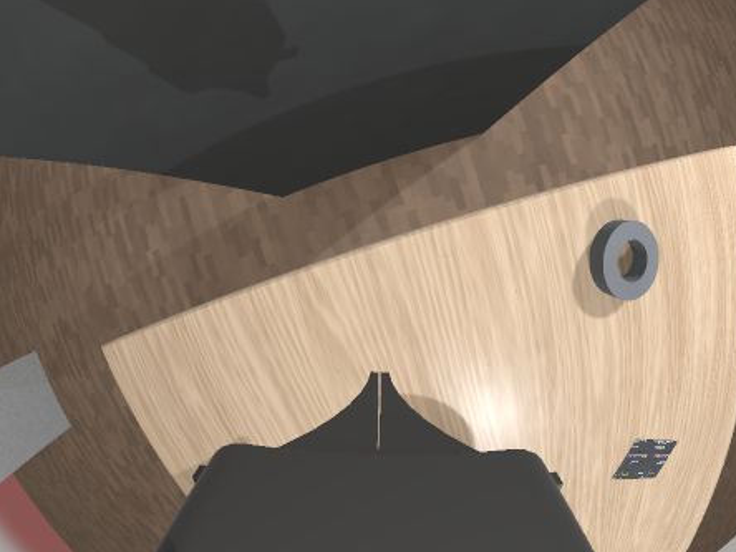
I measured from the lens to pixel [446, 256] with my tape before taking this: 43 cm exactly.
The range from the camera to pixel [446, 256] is 43 cm.
